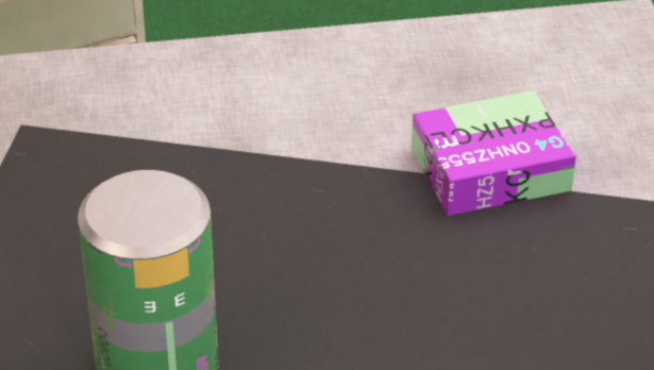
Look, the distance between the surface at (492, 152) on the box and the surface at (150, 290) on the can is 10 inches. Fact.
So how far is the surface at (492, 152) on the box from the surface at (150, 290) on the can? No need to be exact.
10 inches
